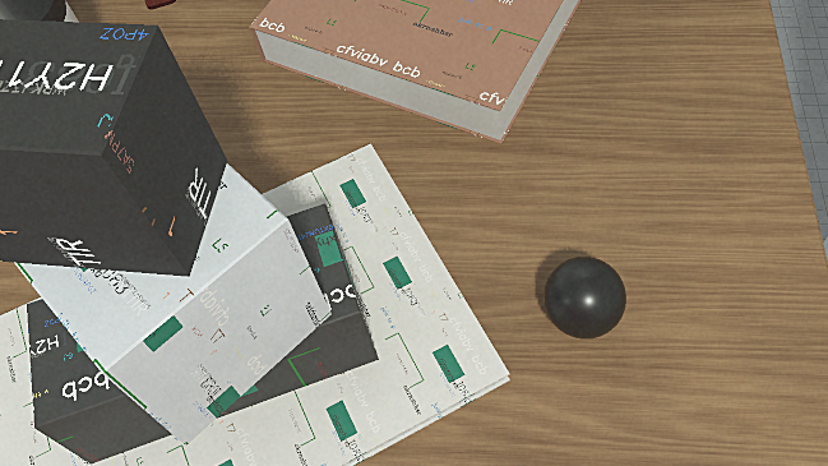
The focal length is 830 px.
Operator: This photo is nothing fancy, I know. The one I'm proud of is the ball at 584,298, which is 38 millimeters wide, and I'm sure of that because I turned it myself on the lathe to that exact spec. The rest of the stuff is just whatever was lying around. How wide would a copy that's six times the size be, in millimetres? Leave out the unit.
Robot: 228
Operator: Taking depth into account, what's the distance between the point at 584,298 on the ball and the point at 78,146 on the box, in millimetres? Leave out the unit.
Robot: 238
